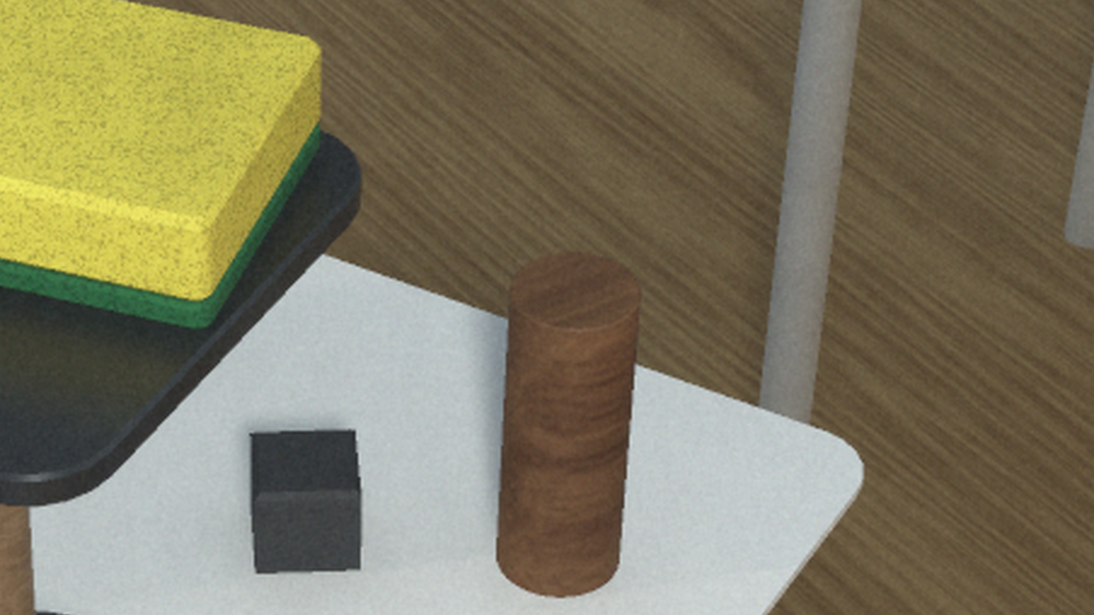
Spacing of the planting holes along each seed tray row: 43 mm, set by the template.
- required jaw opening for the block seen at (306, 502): 26 mm
